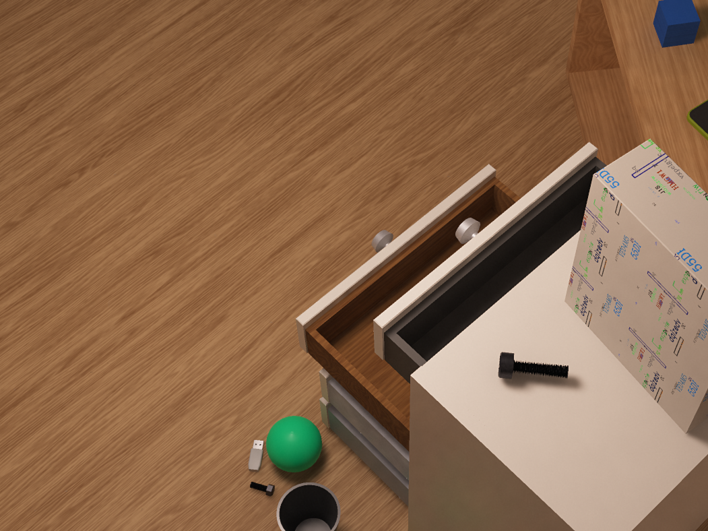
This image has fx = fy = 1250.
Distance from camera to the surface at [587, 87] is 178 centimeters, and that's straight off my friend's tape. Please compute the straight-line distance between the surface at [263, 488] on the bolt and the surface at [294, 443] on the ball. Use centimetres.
7.5 centimeters
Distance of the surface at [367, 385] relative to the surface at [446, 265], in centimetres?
I get 19.7 centimeters.
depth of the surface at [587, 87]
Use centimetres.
Based on your figure, 178 centimeters.
